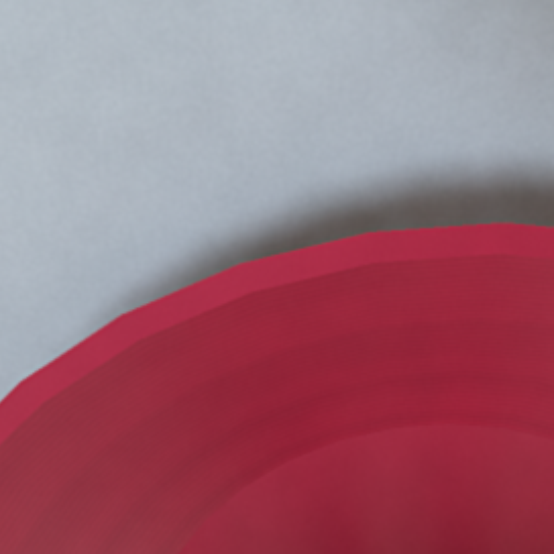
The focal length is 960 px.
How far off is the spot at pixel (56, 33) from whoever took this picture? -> Roughly 0.105 metres
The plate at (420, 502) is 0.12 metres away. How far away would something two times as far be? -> 0.24 metres
